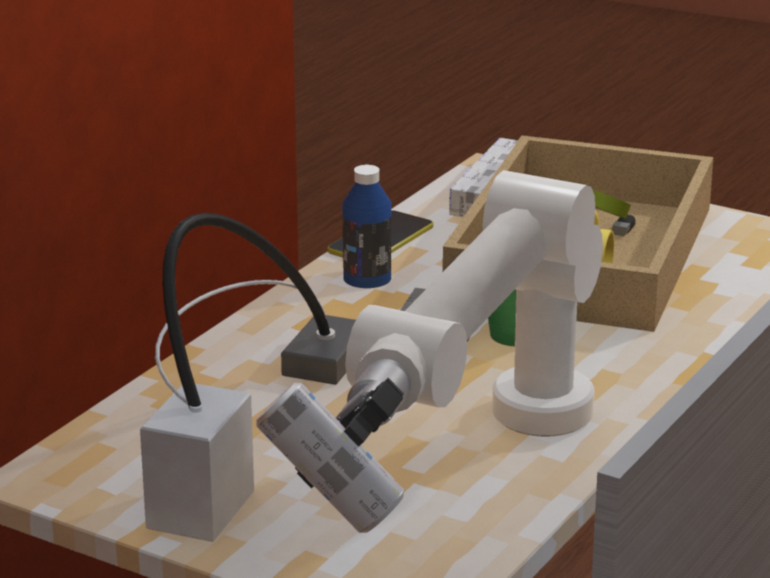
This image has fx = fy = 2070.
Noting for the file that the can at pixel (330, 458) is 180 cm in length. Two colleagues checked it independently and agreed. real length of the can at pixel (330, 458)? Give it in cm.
Roughly 13 cm. The 180 cm figure must have the wrong number or unit.

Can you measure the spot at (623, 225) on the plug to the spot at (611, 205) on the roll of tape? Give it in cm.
4 cm

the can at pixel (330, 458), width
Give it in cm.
5 cm

